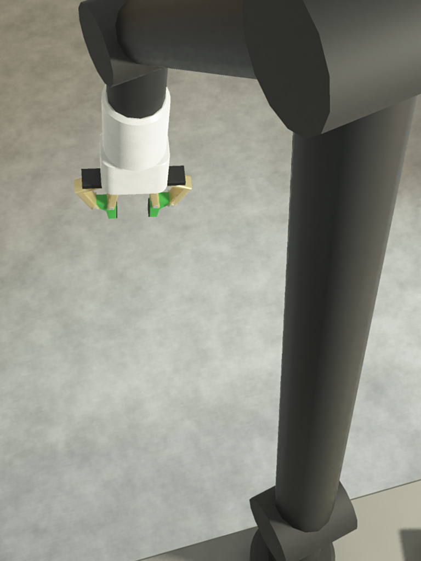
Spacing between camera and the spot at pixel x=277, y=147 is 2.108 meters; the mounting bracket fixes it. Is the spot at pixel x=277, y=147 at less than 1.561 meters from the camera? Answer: nope
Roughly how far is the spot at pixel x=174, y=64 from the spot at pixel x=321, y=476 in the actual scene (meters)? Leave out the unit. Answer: 0.281
